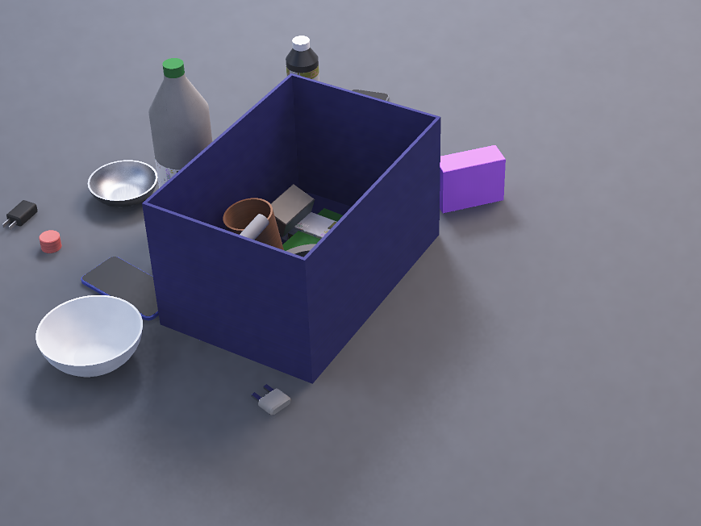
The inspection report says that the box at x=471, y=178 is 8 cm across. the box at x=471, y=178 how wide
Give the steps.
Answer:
True size ≈ 8.0 cm (your figure)
No estimate is needed, so the answer is 8.0 cm.
